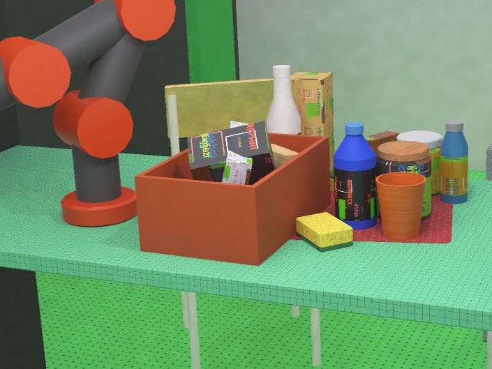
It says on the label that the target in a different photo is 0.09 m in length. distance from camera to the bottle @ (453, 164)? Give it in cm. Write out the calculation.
Real span ≈ 14.1 cm
Opposite edges: (454, 121), (454, 203)
Span in pixels = 203 - 121 = 82 px
Focal length ≈ 990 px
Distance = focal length * real span / span in pixels = 990 * 14.1 / 82 = 170.2 cm
